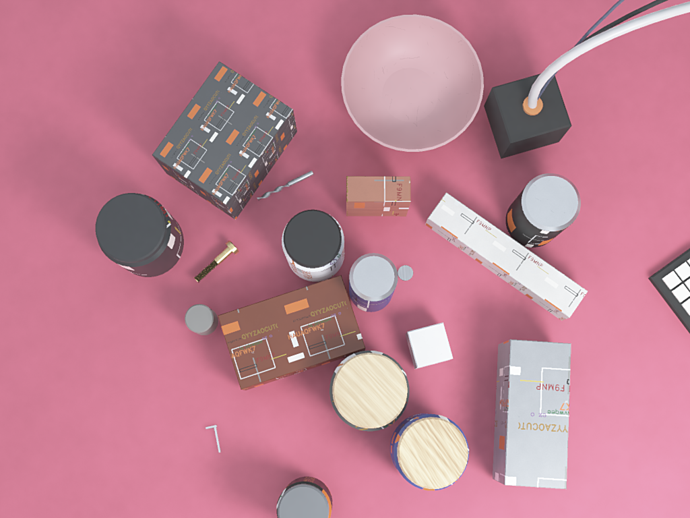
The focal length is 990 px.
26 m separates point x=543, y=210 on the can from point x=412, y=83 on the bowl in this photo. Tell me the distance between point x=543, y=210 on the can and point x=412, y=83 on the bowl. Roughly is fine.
That 26 m doesn't fit this picture. I'd estimate 26 centimetres.
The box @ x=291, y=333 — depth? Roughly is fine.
about 114 centimetres
